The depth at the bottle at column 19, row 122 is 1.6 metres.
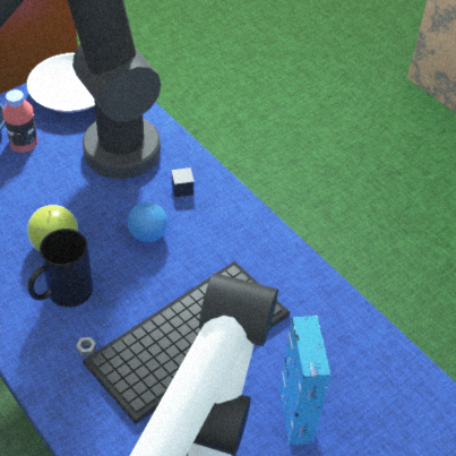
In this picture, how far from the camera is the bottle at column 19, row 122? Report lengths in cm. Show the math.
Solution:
Distance = 160.0 cm (your figure)
There's nothing to calculate: the depth is 160.0 cm.
